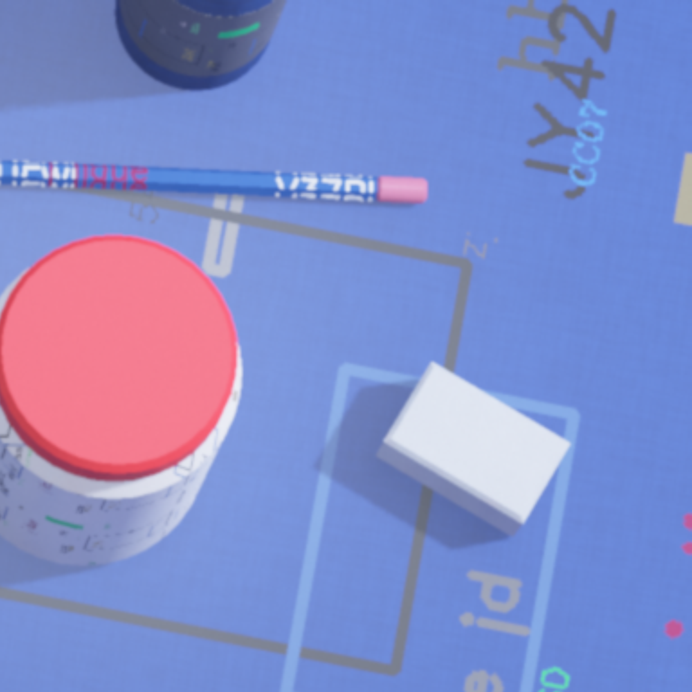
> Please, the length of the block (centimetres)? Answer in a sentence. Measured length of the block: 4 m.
About 4cm, going by the photo. Is 4 m a typo?
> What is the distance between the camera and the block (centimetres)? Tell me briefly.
194cm, roughly.
